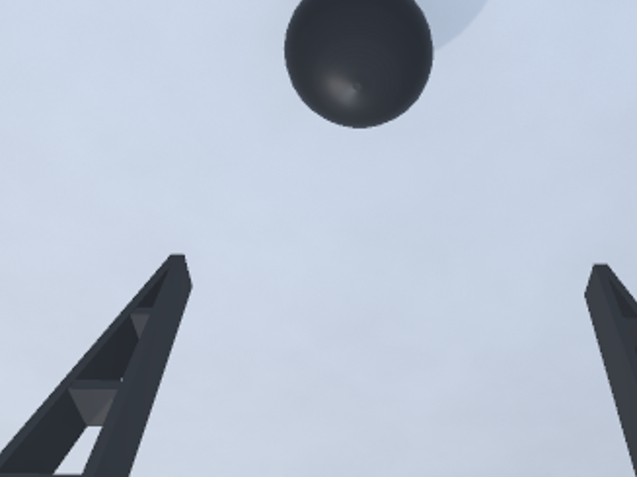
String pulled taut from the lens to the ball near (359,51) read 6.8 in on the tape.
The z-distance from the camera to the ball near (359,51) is 6.8 in.
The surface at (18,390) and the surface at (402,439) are 8.1 in apart.
